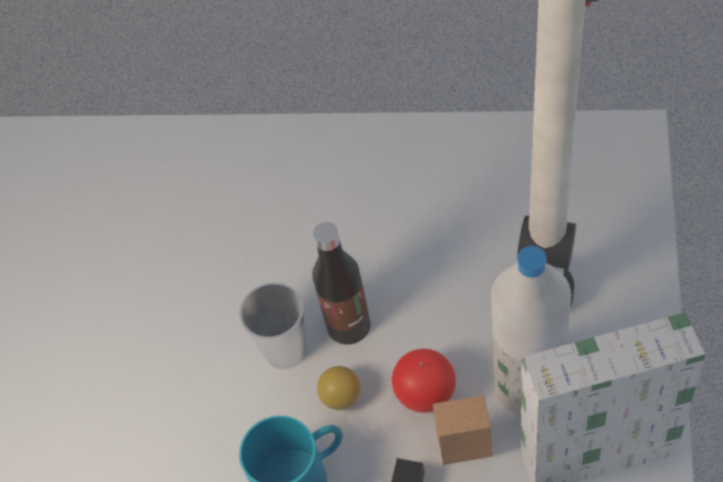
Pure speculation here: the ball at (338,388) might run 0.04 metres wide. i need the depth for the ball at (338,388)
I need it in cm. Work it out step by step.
True size ≈ 5.4 cm
Edges: (323, 403), (353, 373)
Apparent size = √((353 − 323)² + (403 − 373)²) = 42 px
Focal length ≈ 1190 px
Distance from the camera = focal length × true size / apparent size = 1190 × 5.4 / 42 = 153.0 cm
